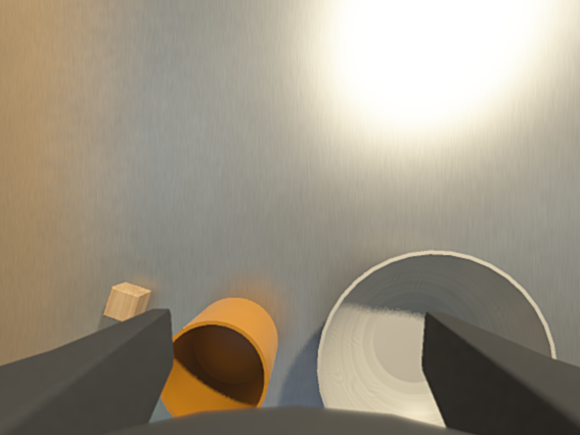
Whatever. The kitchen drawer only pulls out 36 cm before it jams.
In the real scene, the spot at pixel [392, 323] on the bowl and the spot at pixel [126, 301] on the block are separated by 26 cm, point to point.
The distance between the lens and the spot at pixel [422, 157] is 38 cm.
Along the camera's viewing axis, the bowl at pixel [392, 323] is 37 cm out.
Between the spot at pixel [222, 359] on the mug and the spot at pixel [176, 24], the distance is 35 cm.
